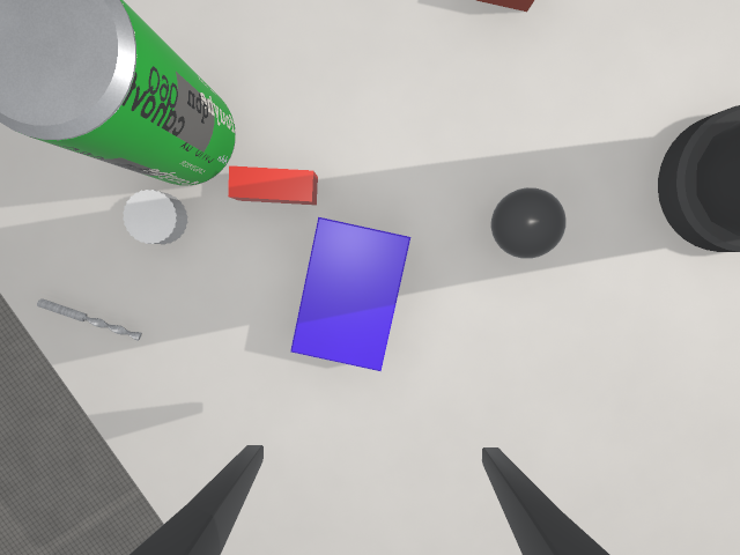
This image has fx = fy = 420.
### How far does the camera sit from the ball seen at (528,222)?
Along the camera's viewing axis, the ball seen at (528,222) is 9.2 in out.

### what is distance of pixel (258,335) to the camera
The distance from the camera to pixel (258,335) is 11.1 in.

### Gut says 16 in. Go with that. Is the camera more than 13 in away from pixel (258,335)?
No.

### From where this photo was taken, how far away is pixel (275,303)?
Along the camera's viewing axis, pixel (275,303) is 11.1 in out.

